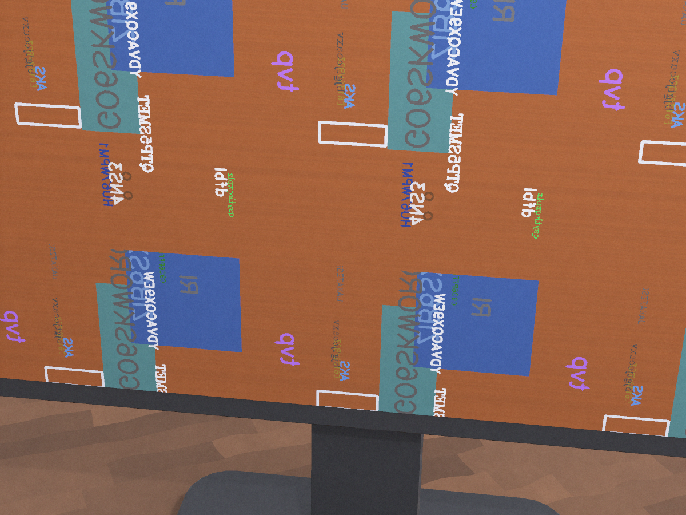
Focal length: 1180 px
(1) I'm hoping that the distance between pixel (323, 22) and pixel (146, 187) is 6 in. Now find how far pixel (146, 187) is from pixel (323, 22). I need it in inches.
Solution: 4
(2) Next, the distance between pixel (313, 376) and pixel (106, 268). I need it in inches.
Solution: 4
